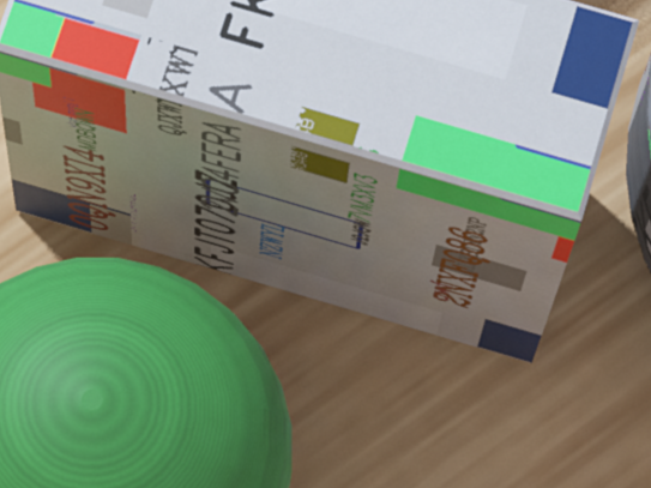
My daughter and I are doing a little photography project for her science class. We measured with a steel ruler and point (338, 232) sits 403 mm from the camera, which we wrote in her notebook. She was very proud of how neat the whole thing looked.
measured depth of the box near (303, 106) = 378 mm
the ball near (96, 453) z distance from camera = 376 mm
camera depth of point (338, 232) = 403 mm
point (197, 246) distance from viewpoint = 424 mm
